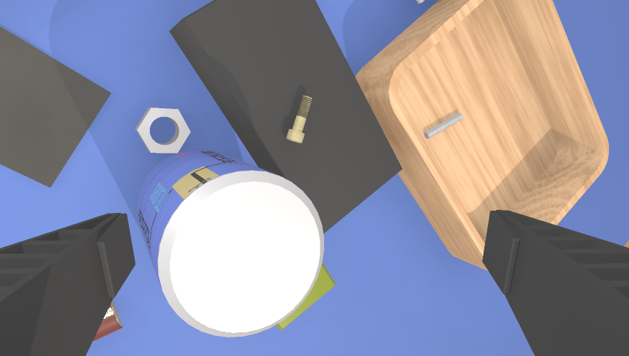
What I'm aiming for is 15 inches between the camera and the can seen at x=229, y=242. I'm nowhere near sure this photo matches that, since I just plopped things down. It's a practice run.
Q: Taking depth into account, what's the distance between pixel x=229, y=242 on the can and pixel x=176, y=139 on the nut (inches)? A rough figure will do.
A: 4 inches
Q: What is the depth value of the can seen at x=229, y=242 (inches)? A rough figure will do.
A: 7 inches
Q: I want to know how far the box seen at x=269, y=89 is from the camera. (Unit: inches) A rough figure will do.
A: 10 inches
